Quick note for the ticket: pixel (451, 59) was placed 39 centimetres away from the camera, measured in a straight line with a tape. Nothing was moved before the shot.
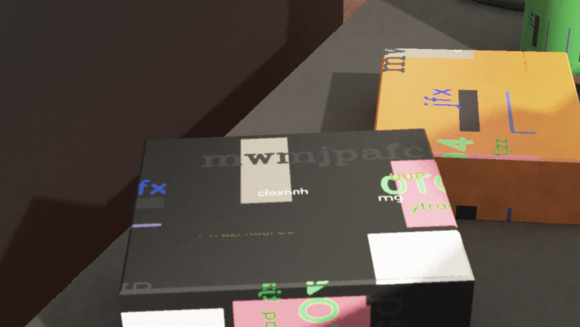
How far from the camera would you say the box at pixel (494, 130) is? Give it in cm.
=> 33.9
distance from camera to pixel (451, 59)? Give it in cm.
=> 39
